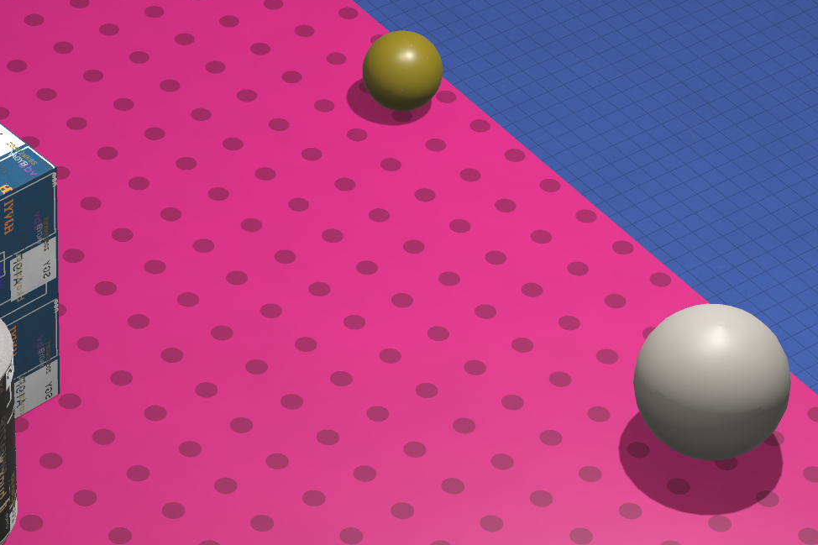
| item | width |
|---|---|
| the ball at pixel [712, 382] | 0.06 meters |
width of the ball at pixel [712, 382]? 0.06 meters
